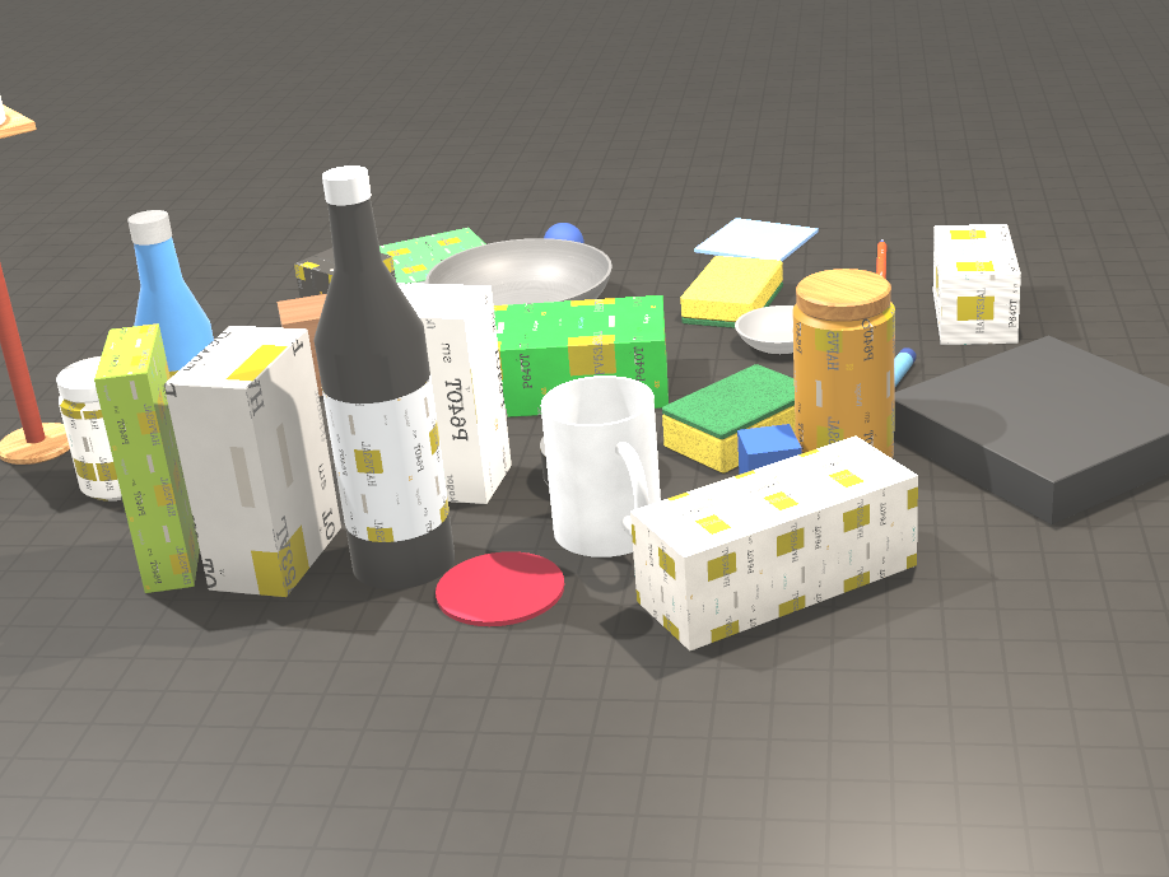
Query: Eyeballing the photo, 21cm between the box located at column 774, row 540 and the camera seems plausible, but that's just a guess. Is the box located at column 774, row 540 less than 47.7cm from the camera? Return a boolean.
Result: false
